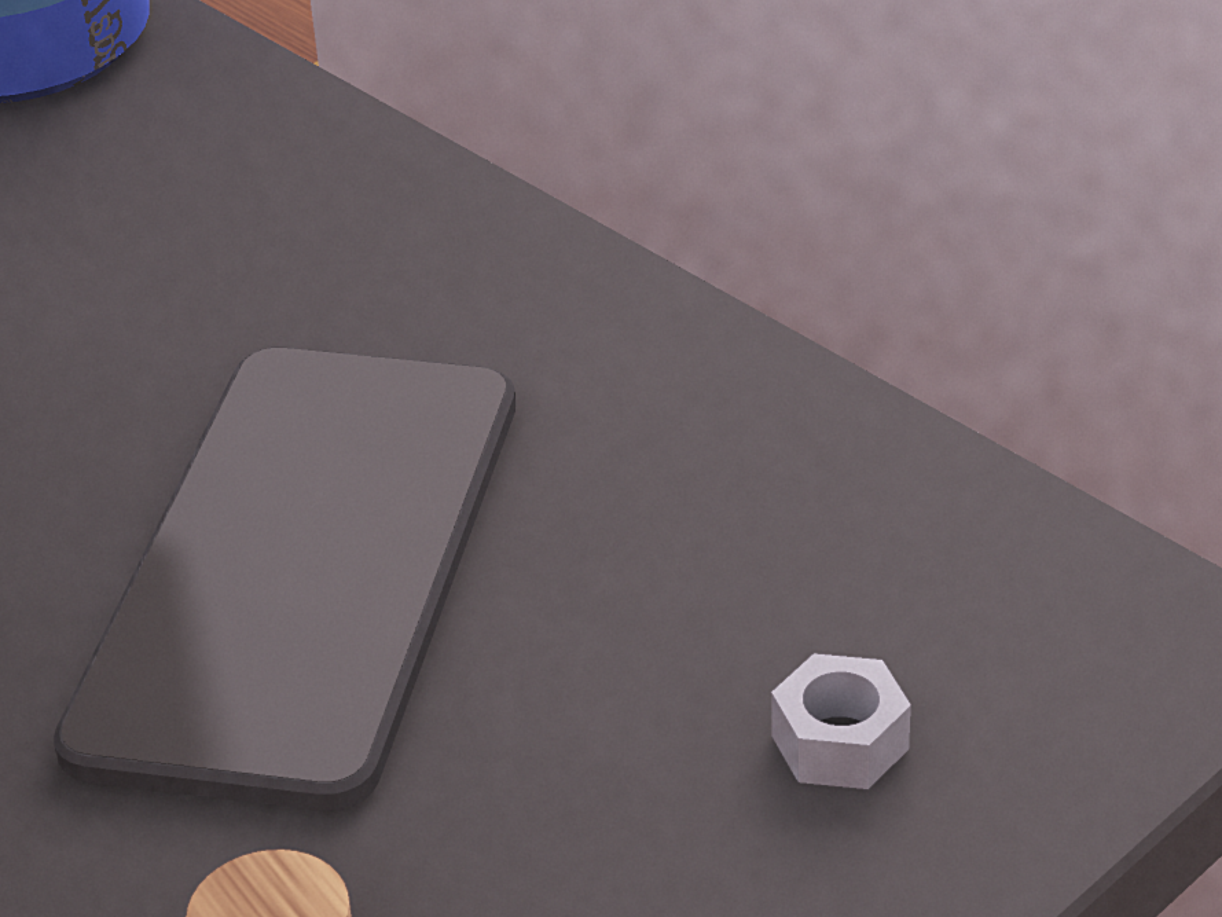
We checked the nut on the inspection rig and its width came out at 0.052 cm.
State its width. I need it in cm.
Roughly 2.9 cm. The 0.052 cm figure must have the wrong number or unit.
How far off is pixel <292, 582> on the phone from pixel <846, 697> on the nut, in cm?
12.9 cm
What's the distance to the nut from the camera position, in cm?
59.8 cm
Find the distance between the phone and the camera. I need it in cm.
62.3 cm
